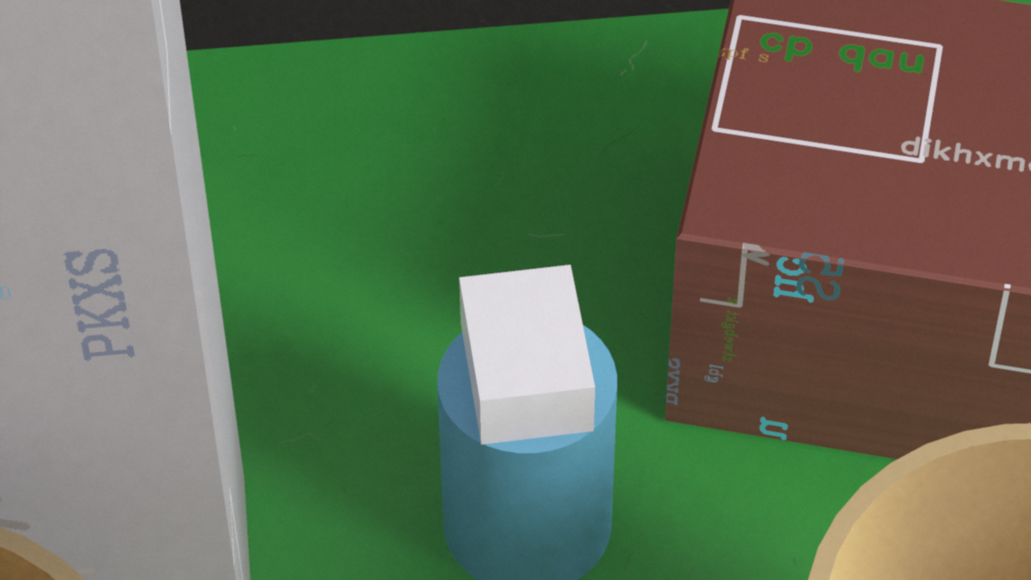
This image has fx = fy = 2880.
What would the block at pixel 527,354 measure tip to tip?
2.9 cm
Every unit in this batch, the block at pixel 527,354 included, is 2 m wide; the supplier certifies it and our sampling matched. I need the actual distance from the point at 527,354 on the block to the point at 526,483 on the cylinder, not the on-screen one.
2.4 cm
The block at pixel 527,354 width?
I think there's been a mix-up: it looks like 2 cm, not 2 m.
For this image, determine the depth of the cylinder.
49.5 cm
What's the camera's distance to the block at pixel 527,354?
48.6 cm
